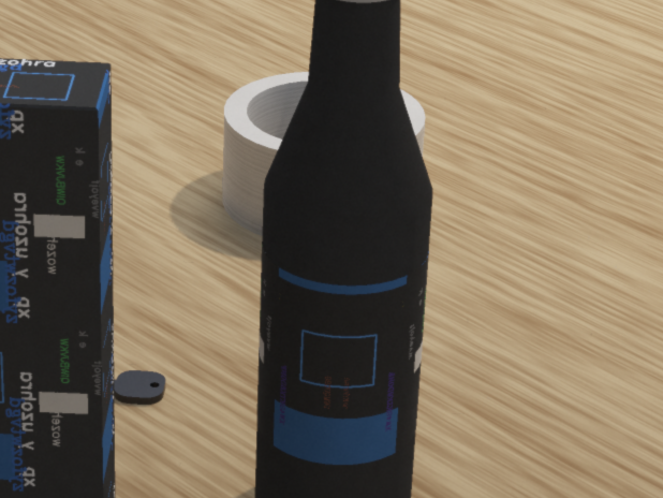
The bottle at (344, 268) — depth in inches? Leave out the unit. 27.7
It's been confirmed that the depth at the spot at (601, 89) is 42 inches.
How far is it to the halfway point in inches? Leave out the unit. 21
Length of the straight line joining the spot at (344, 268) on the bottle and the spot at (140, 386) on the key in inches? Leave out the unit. 6.5
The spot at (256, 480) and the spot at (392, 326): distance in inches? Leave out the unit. 3.5
